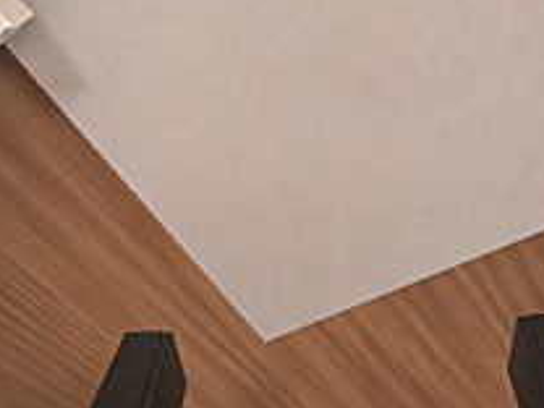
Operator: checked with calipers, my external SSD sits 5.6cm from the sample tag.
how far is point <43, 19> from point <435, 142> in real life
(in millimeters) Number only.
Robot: 162
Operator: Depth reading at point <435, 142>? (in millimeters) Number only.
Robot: 253
